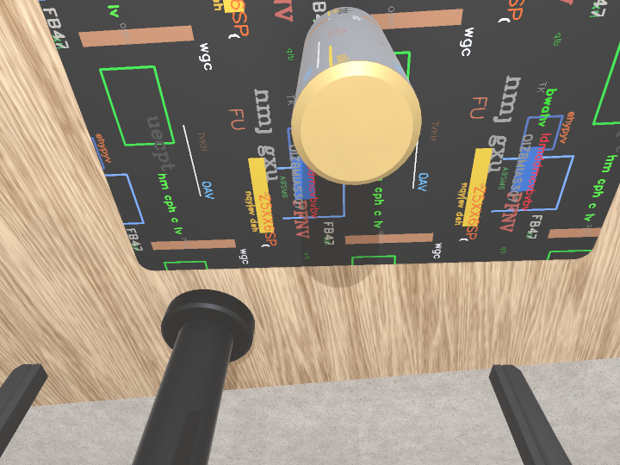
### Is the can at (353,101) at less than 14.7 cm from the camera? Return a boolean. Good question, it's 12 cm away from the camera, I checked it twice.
true

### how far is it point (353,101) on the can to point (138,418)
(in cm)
roughly 152.8 cm

